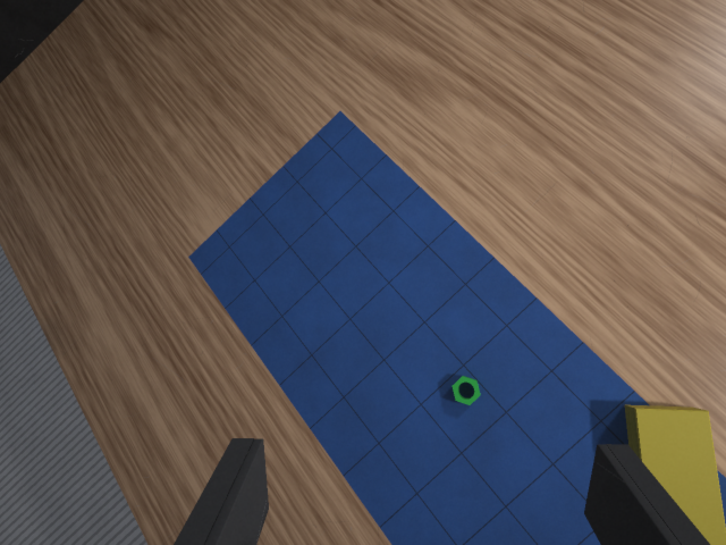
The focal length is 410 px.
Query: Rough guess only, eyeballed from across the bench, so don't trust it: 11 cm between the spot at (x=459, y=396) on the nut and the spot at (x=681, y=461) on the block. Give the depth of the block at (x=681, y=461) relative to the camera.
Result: Roughly 24.8 cm
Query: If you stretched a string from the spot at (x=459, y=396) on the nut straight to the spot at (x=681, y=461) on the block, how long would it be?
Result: Roughly 14.5 cm
